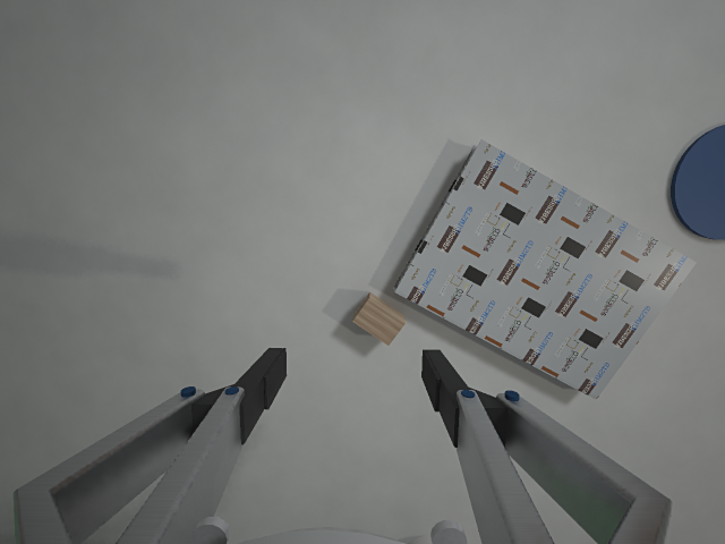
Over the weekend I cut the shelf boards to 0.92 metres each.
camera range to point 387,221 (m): 0.291
